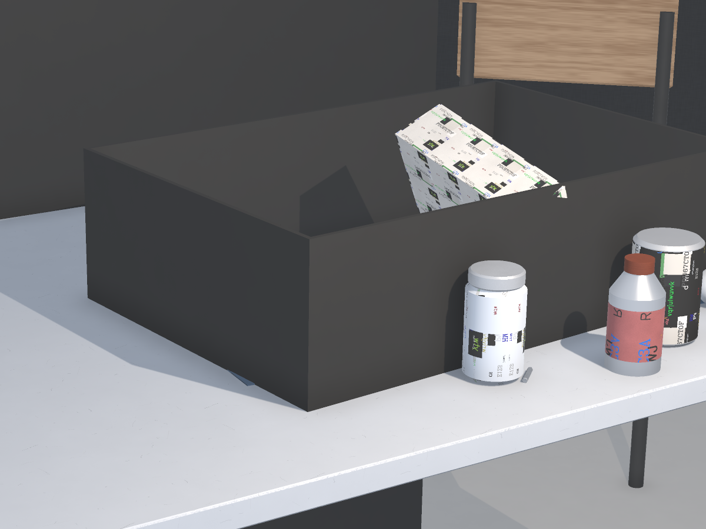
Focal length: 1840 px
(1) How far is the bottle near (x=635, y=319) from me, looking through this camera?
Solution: 1.81 metres
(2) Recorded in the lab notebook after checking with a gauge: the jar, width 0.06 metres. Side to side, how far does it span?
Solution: 0.06 metres
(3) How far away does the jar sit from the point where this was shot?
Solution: 1.78 metres
